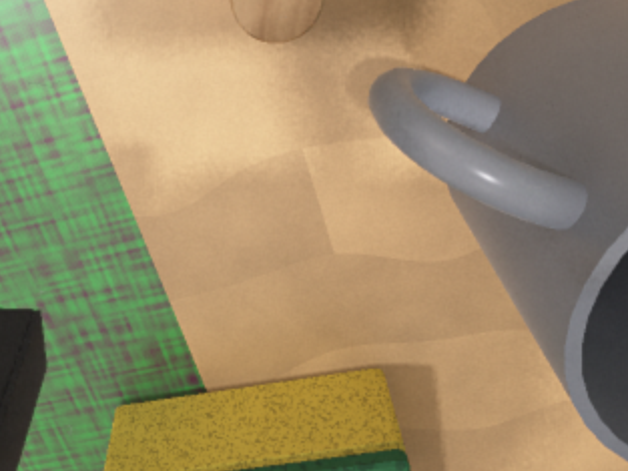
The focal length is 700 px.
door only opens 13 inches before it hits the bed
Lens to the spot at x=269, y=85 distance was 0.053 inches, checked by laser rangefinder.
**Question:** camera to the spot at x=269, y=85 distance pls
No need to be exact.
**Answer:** It looks closer to 8 inches, so I'd double-check that 0.053 inches.

